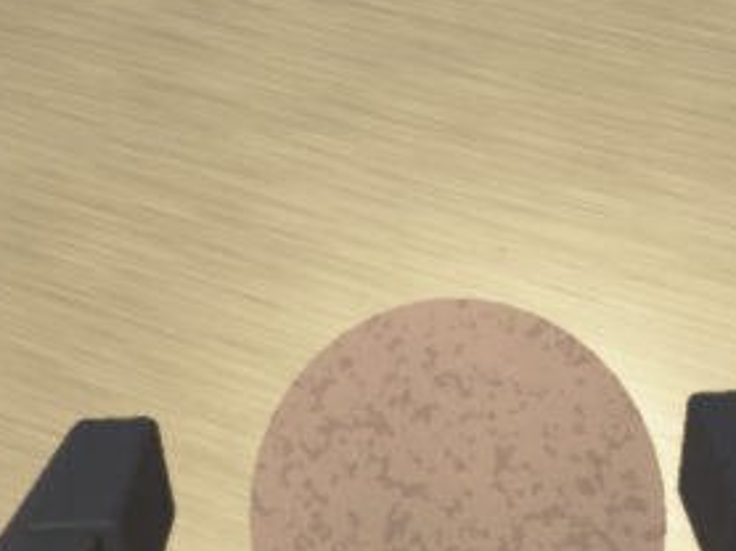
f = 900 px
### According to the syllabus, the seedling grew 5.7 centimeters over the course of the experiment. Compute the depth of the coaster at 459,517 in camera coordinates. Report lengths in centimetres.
21

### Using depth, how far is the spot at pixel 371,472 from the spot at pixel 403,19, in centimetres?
12.1

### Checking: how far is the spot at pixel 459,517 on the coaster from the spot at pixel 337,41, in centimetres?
13

